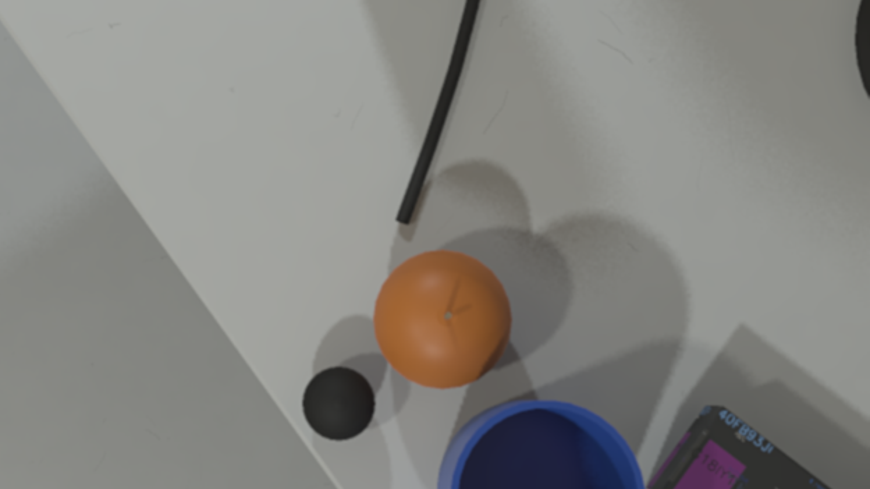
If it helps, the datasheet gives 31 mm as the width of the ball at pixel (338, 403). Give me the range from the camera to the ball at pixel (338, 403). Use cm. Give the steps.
Physical span ≈ 3.1 cm (as stated)
Edge pixels: (313, 377), (364, 428)
Apparent span = √((364 - 313)² + (428 - 377)²) = 72 px
Focal length ≈ 1860 px
Distance from the camera = focal length × physical span / apparent span = 1860 × 3.1 / 72 = 80.1 cm
